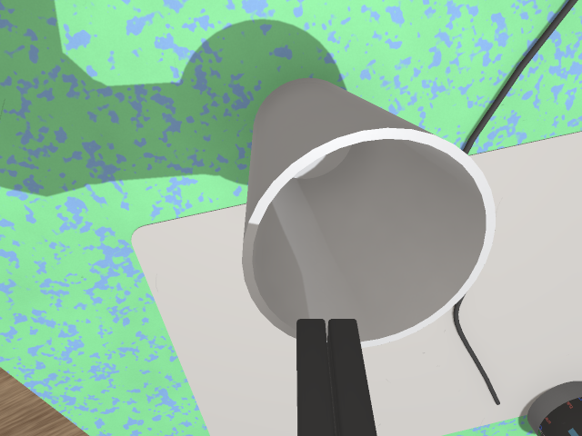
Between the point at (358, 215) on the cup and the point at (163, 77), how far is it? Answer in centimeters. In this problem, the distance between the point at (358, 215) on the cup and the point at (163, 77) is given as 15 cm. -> 15
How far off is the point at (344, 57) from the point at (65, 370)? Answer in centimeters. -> 34
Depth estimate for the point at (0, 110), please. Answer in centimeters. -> 28.5
